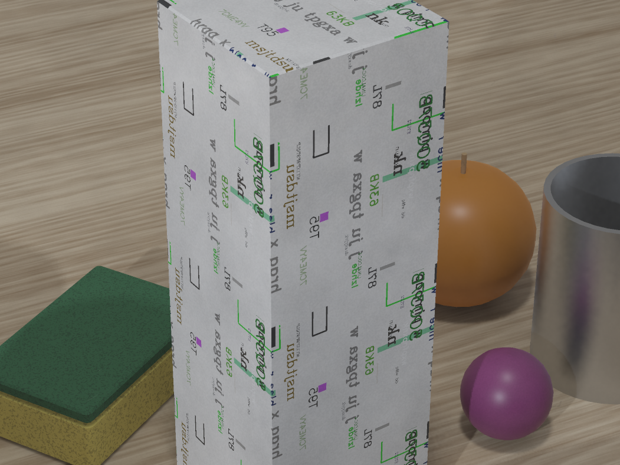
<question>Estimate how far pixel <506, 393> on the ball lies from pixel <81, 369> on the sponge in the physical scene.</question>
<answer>Roughly 0.18 metres</answer>
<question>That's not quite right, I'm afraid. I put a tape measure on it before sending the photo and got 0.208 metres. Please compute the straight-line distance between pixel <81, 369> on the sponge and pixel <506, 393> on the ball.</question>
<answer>0.208 metres</answer>
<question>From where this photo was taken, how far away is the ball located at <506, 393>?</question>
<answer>Roughly 0.887 metres</answer>
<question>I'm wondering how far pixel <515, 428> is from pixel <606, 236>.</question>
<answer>Roughly 0.103 metres</answer>
